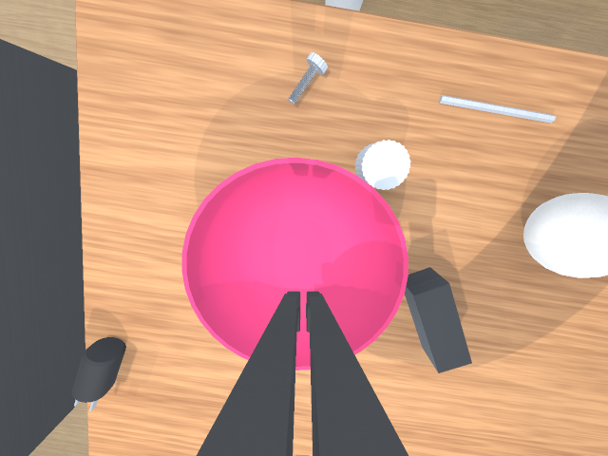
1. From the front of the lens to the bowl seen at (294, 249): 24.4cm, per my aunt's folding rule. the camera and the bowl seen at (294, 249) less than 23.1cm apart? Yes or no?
no
